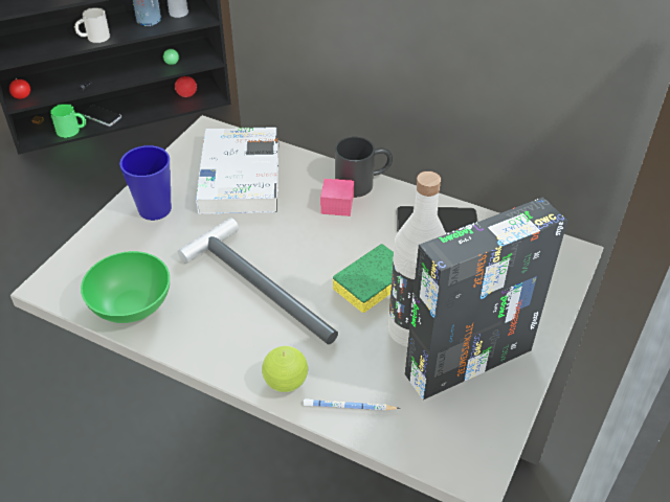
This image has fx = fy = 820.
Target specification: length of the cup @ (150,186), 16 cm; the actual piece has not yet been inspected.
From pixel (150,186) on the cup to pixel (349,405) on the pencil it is 51 cm.
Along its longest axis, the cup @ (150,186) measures 12.5 cm.
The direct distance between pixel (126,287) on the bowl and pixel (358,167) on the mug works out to 44.3 cm.
